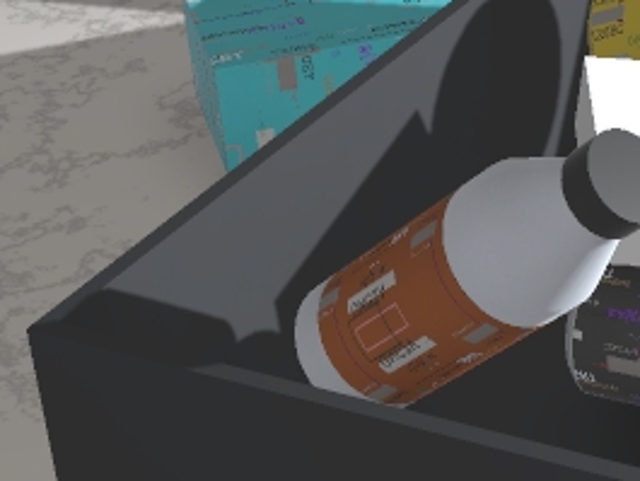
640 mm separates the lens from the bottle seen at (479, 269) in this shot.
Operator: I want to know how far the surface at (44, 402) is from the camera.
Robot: 683 mm
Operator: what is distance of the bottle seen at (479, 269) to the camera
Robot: 640 mm
